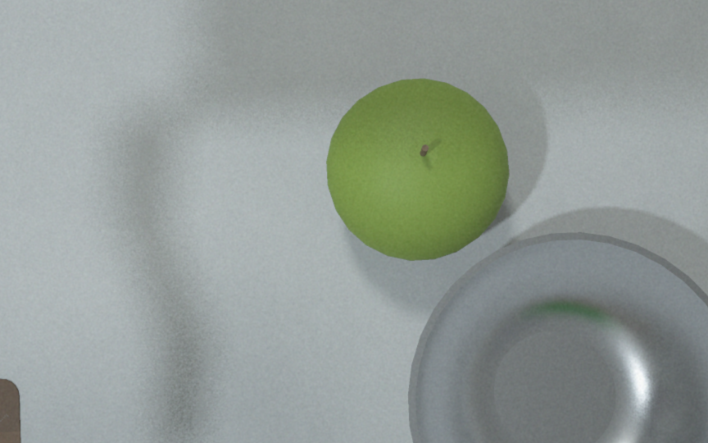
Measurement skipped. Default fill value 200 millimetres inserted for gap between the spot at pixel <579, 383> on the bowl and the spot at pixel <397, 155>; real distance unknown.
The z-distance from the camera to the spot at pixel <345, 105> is 373 millimetres.
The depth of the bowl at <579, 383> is 354 millimetres.
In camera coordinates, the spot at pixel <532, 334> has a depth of 357 millimetres.
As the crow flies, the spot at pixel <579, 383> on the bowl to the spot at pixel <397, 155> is 139 millimetres.
